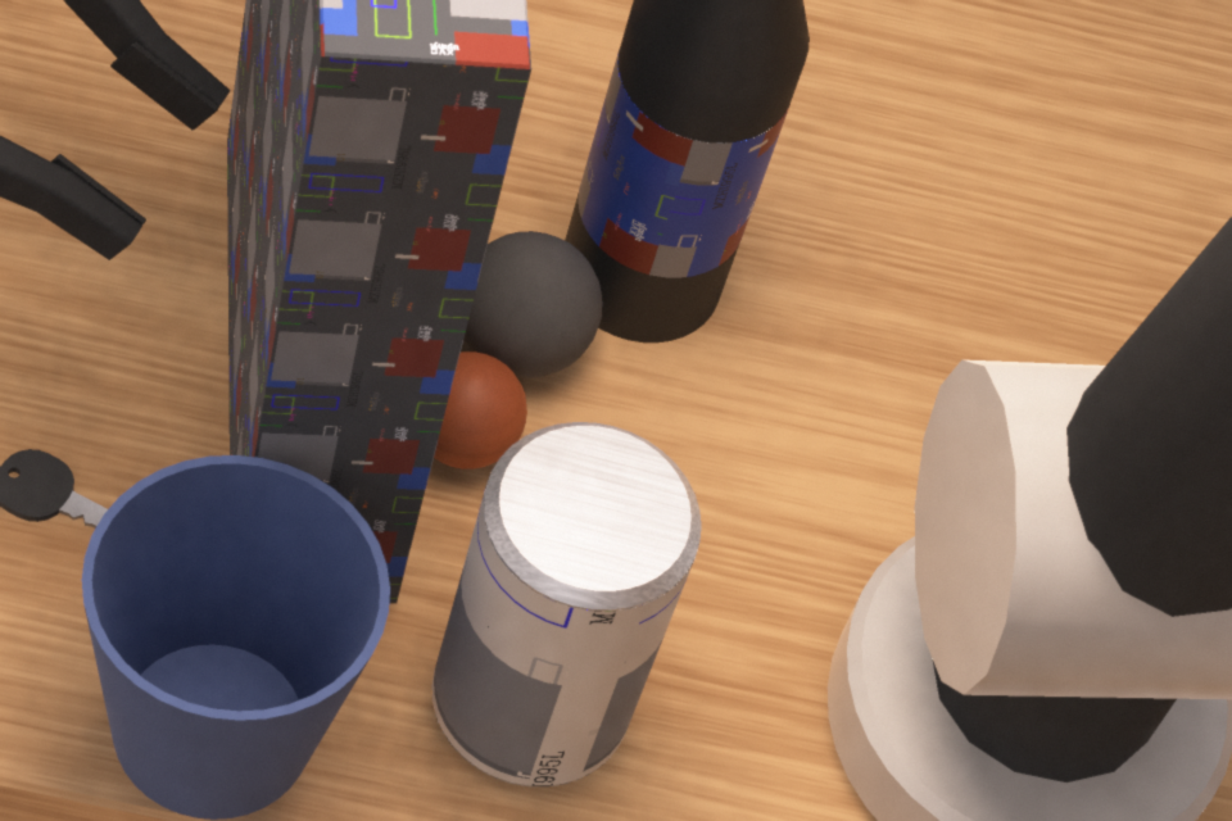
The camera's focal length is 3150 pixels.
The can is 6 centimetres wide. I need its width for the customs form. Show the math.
Physical size ≈ 6.0 cm (your figure)
No estimate is needed, so the answer is 6.0 cm.
